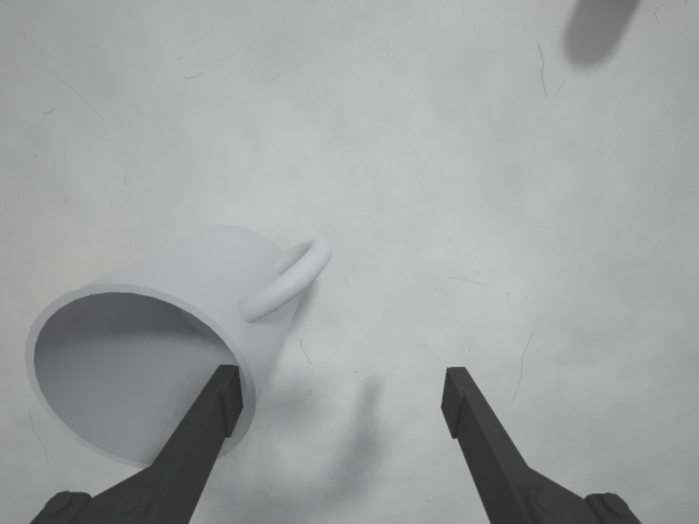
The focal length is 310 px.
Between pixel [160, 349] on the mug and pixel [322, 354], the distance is 97 mm.
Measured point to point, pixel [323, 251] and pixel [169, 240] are 116 mm apart.
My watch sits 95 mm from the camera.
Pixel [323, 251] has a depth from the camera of 127 mm.
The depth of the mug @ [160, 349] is 170 mm.
